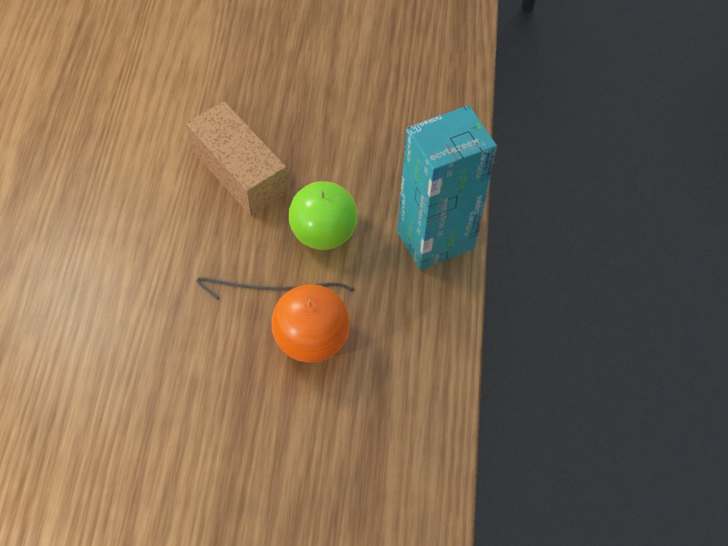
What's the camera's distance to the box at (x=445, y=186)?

1034 millimetres

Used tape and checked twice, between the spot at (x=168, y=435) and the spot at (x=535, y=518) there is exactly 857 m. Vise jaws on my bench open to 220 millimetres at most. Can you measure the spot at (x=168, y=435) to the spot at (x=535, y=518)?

857 m can't be right. It looks like about 857 millimetres.

